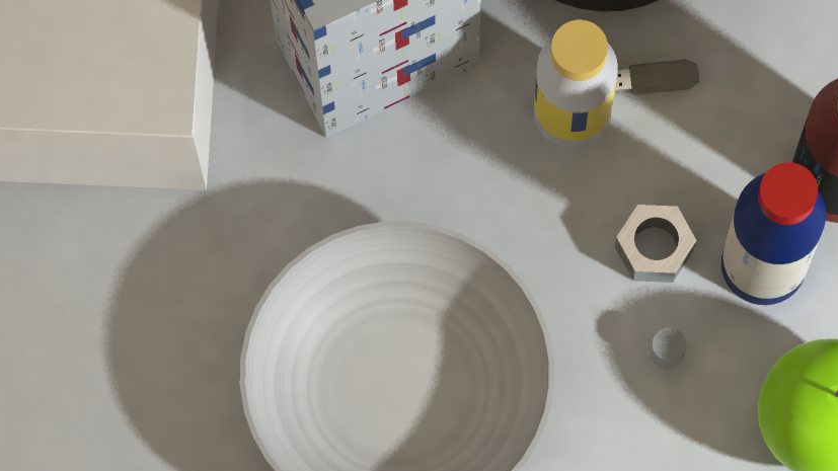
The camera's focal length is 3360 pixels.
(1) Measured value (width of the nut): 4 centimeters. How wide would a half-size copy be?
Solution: 2 centimeters
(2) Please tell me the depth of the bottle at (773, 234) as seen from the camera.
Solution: 163 centimeters
